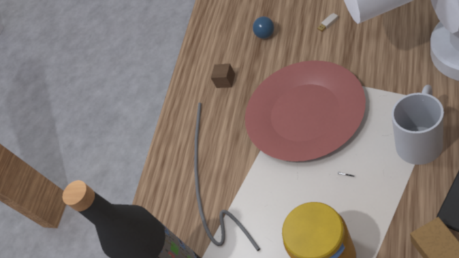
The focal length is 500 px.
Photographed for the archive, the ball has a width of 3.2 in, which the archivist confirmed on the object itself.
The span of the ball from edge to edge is 3.2 in.
